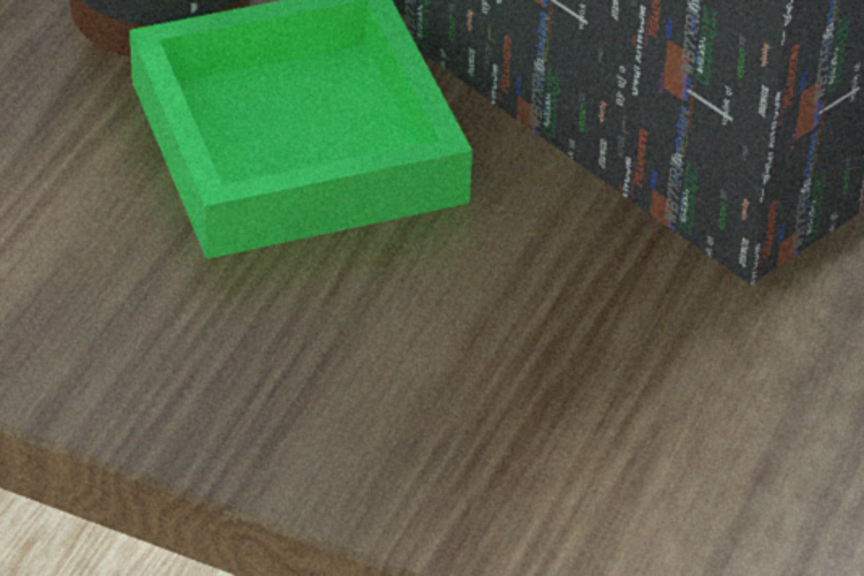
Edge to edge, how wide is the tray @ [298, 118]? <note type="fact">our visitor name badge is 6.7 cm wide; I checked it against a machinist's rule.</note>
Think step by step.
Depth: about 99.0 cm
Endpoints: (161, 145), (437, 87)
Span in pixels = sqrt((437 - 161)^2 + (145 - 87)^2) = 282 px
Focal length: about 3050 px
Real span = depth * span in pixels / focal length = 99.0 * 282 / 3050 = 9.2 cm
